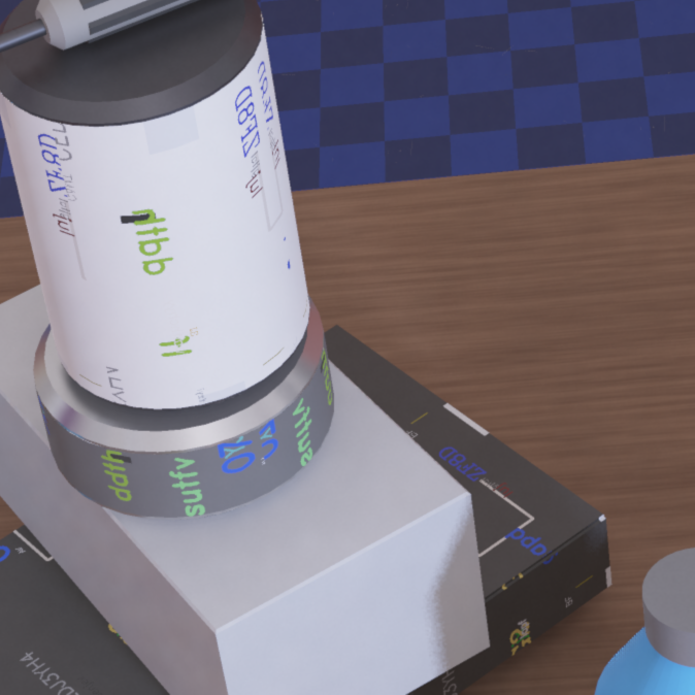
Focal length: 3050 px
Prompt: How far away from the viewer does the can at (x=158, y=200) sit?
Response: roughly 80.4 centimetres

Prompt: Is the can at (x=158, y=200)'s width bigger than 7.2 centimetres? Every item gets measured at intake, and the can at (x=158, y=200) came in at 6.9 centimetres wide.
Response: nope

